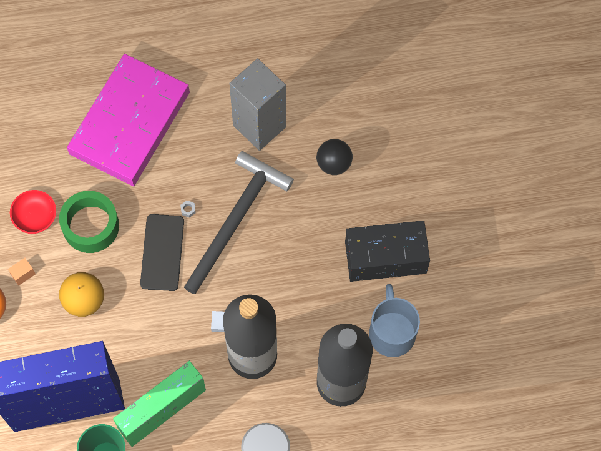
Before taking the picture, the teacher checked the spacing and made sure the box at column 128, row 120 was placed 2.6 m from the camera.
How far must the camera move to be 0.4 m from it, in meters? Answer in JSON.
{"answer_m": 2.2}
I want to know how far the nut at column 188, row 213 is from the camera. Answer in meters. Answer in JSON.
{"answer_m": 2.57}
